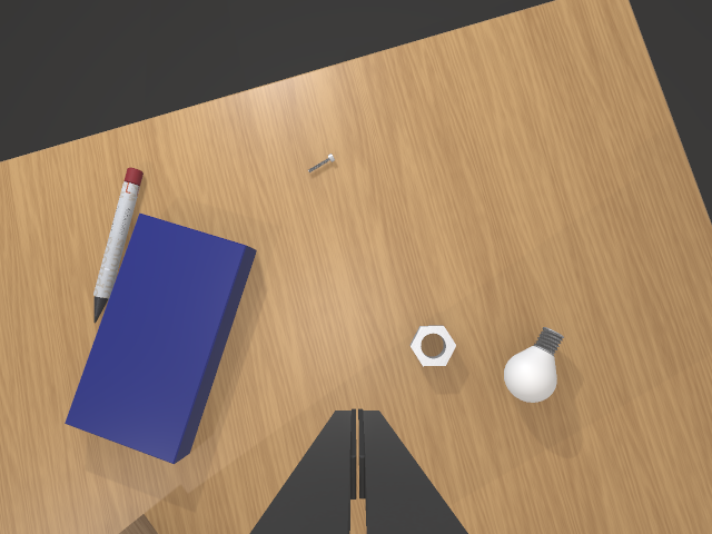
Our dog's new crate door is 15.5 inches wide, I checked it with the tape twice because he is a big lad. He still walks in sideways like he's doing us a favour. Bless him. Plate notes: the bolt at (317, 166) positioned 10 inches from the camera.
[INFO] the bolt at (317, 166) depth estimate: 10 inches
